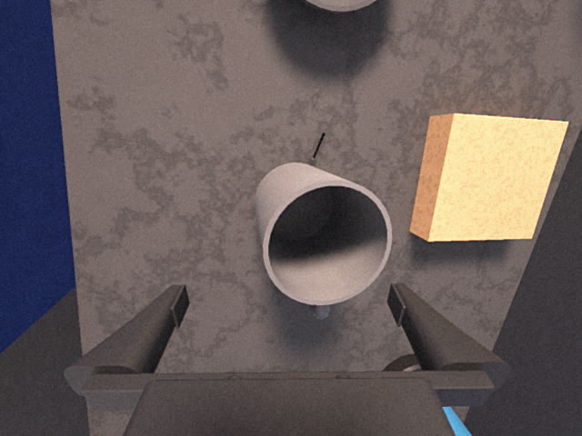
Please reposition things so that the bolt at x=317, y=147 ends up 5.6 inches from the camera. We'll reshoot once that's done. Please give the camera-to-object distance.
9.6 inches
